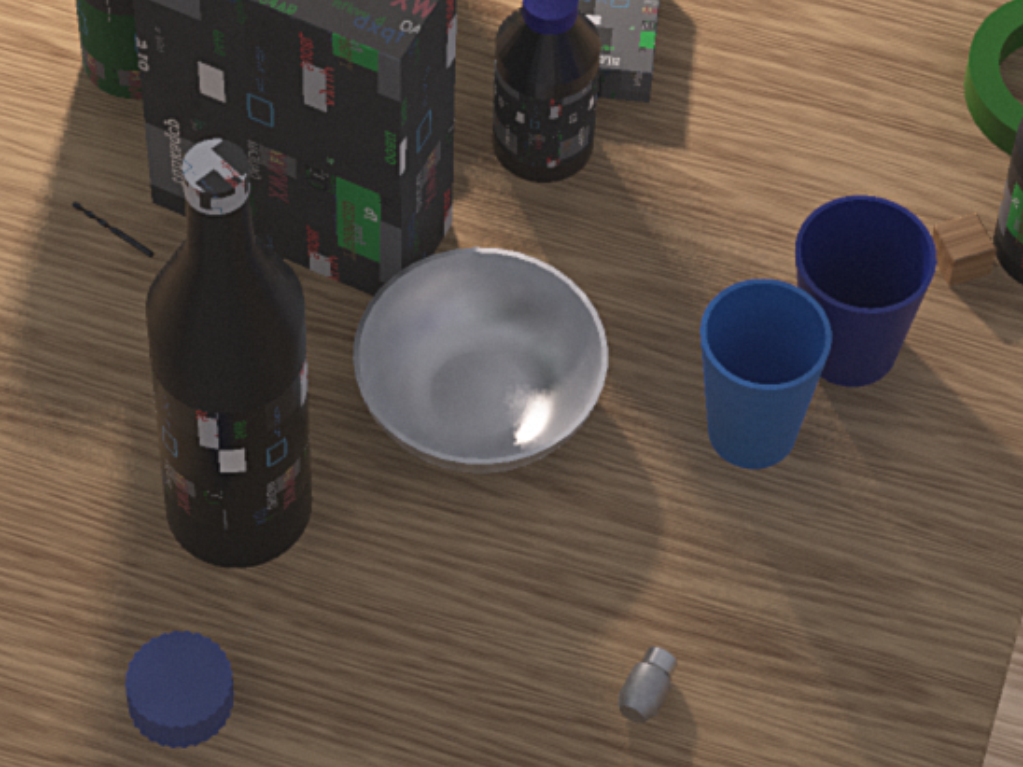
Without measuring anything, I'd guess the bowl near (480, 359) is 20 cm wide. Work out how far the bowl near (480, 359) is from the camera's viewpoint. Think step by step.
Physical size ≈ 13.2 cm
Edges: (353, 361), (605, 361)
Size in the image = 605 − 353 = 252 px
Focal length ≈ 3570 px
Depth = focal length × physical size / size in the image = 3570 × 13.2 / 252 = 187.0 cm
